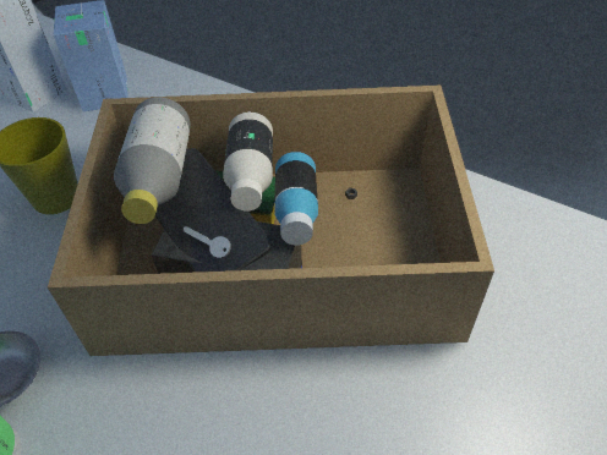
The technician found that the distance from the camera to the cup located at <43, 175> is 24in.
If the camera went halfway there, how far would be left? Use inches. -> 12
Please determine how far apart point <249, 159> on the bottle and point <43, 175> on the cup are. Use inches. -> 9
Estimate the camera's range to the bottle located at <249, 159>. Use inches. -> 21
